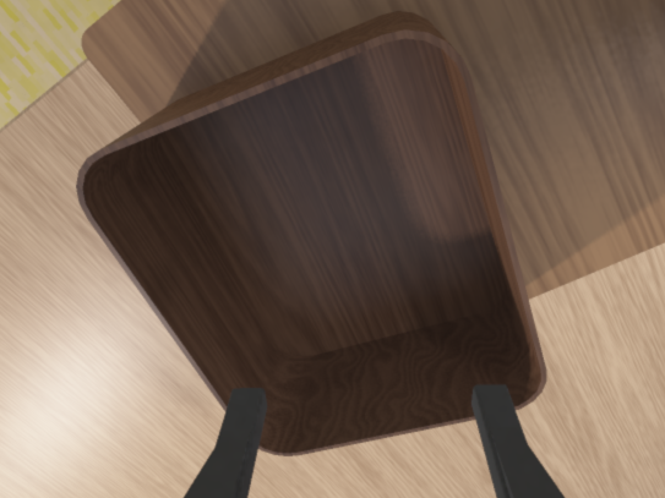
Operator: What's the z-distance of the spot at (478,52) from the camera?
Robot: 24.6cm
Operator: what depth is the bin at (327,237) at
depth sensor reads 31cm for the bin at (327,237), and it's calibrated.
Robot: 31cm
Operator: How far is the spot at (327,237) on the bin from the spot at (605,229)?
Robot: 17.4cm
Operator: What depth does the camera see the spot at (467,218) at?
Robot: 29.4cm
